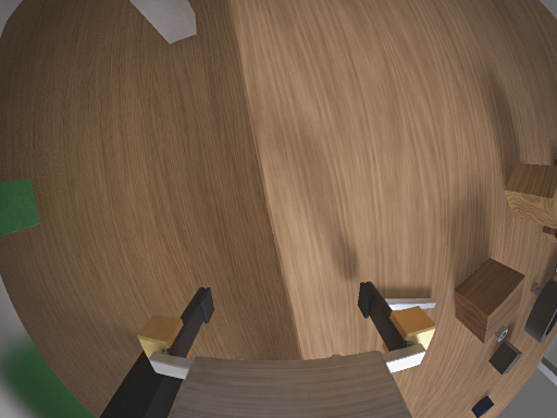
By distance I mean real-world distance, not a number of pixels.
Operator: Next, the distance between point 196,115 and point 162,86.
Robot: 28 centimeters
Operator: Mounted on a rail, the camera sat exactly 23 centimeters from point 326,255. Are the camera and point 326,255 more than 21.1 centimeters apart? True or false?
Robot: true
